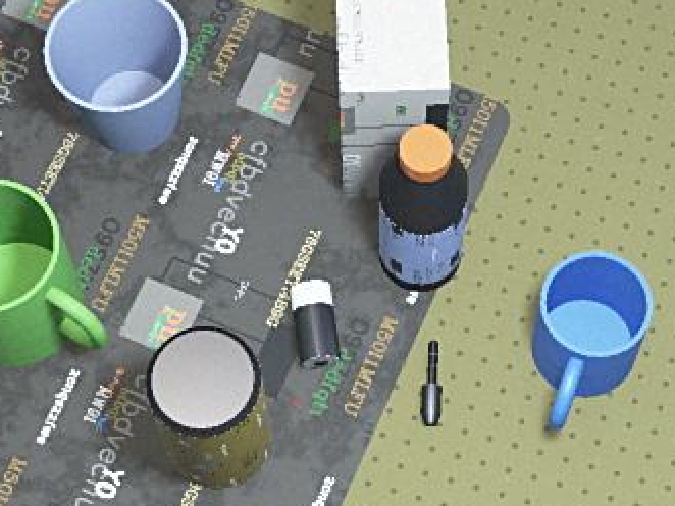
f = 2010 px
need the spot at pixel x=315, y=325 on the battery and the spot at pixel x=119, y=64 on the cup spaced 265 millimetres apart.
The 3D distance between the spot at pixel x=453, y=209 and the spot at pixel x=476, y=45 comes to 207 millimetres.
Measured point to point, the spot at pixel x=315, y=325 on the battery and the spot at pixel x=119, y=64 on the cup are 230 millimetres apart.
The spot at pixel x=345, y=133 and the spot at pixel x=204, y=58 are 174 millimetres apart.
